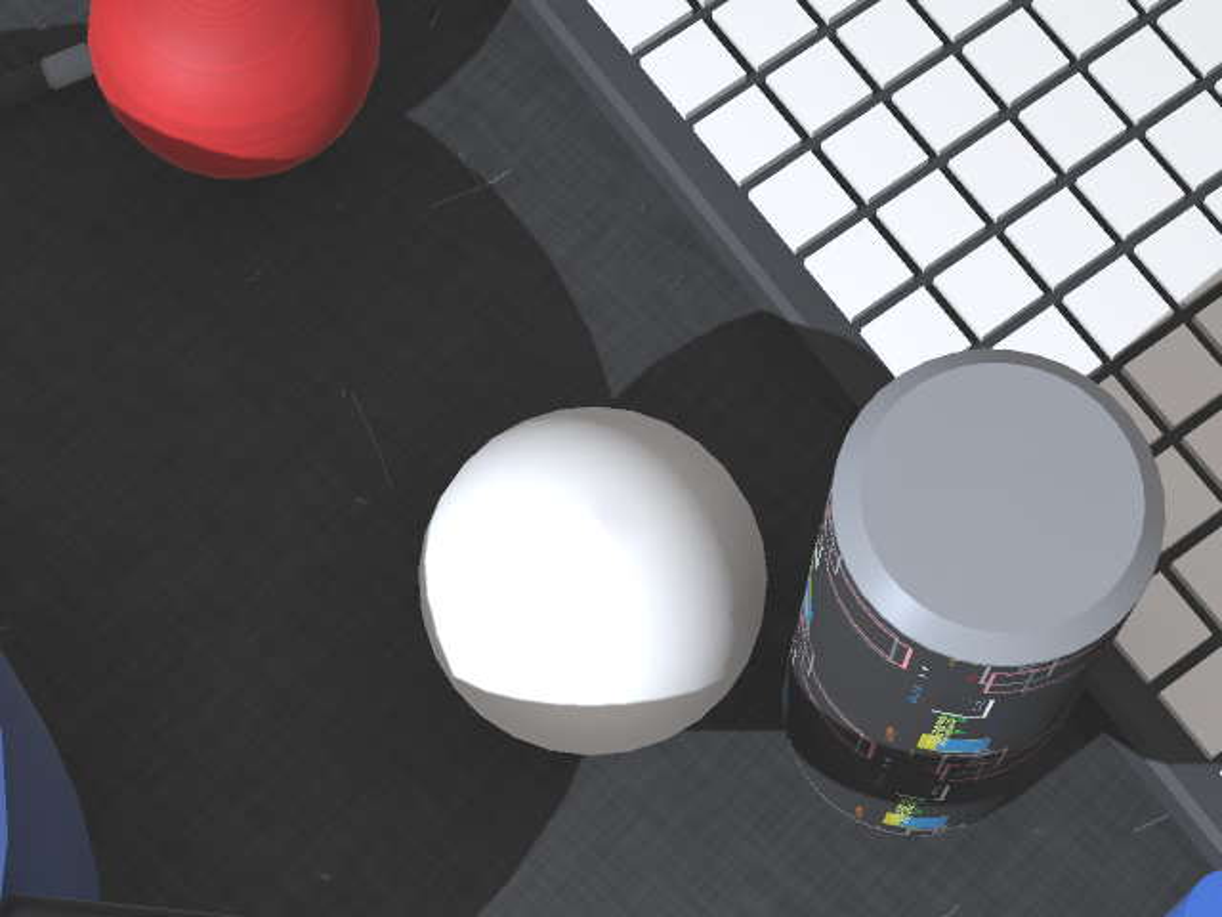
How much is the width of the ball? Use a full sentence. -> Edge to edge, the ball spans 2.6 inches.
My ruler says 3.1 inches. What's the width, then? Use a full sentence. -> The width of the ball is 3.1 inches.
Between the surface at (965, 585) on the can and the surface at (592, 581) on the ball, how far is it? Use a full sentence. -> The surface at (592, 581) on the ball and the surface at (965, 585) on the can are 4.4 inches apart.
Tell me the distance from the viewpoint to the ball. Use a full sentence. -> The distance between the lens and the ball is 24.9 inches.
